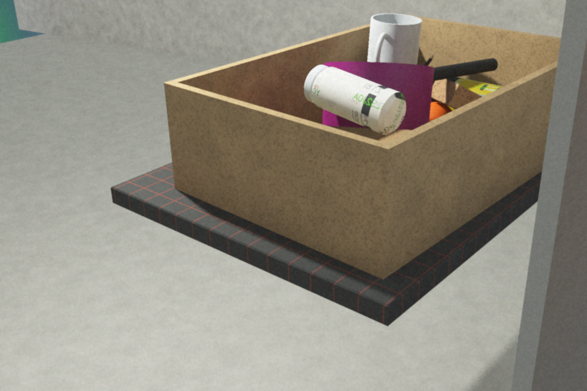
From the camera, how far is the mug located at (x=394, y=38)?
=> I'd estimate 1233 mm.
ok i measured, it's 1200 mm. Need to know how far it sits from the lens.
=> The depth is 1200 mm.
